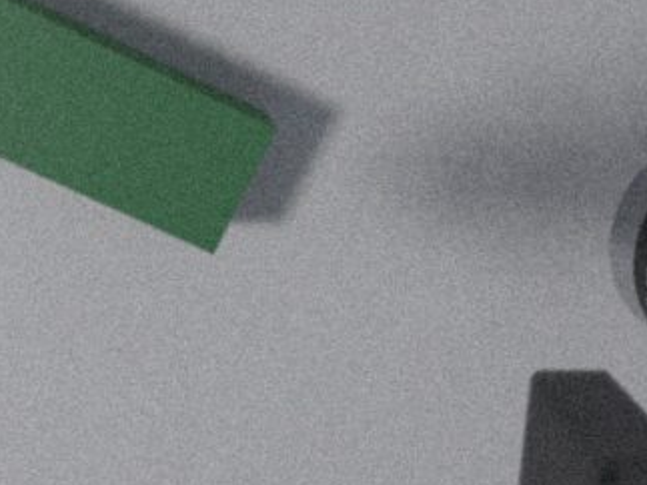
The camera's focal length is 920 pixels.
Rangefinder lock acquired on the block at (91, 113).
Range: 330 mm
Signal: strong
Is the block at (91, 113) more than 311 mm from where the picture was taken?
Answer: yes
